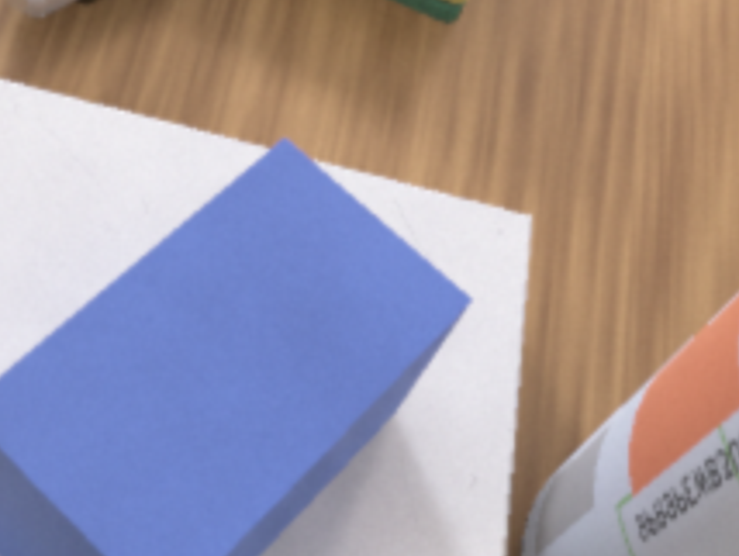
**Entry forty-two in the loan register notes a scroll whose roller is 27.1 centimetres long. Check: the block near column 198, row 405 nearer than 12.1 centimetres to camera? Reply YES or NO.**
NO

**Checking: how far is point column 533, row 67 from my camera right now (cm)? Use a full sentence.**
The camera is separated from point column 533, row 67 by 30.2 centimetres.

